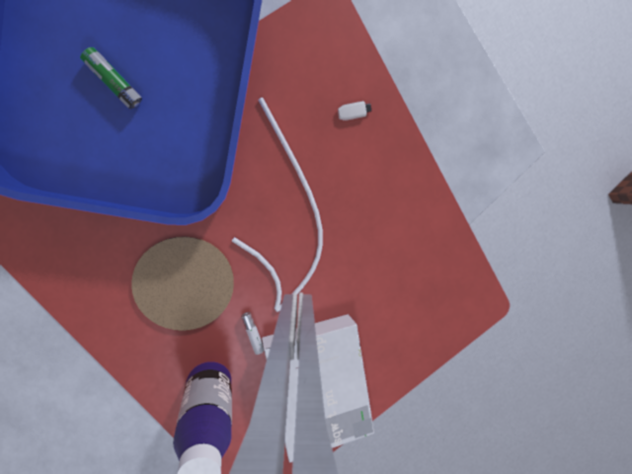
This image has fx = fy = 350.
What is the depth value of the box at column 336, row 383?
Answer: 36.6 cm
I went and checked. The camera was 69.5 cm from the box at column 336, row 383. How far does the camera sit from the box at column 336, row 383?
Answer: 69.5 cm
